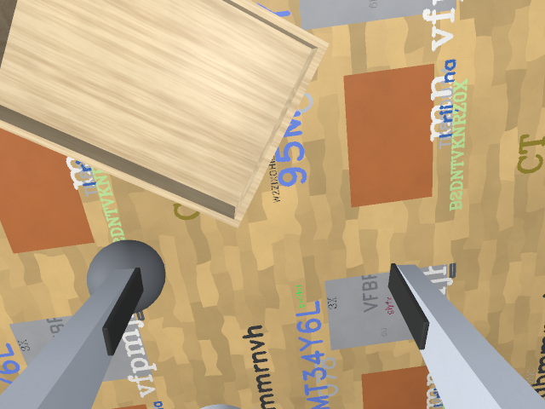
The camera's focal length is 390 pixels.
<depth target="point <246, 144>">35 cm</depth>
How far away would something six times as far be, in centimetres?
210 cm.
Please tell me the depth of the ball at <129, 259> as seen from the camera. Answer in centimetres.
33.1 cm.
